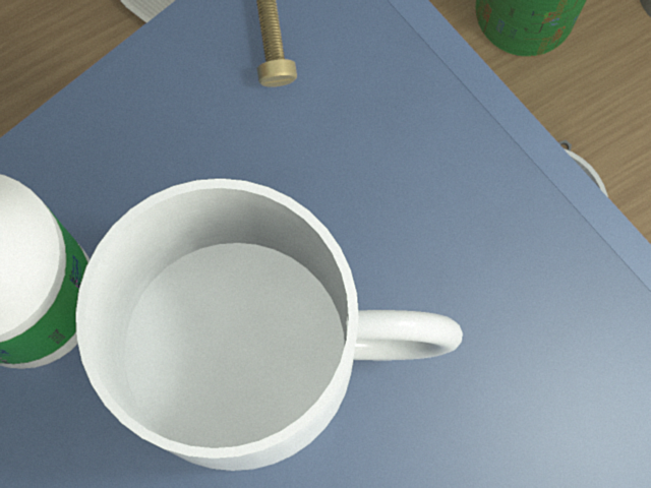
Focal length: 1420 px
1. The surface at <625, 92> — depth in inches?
40.7 inches
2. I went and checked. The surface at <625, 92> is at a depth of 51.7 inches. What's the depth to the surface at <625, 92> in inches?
51.7 inches
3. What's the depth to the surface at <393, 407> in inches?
26.8 inches
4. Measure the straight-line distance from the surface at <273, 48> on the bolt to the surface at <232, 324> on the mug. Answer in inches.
5.4 inches
